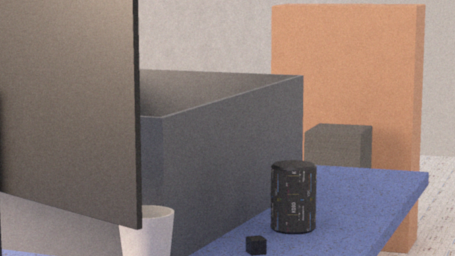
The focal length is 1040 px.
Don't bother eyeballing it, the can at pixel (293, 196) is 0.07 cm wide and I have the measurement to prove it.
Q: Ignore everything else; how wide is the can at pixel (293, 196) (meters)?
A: That 0.07 cm doesn't fit this picture. I'd estimate 0.07 m.
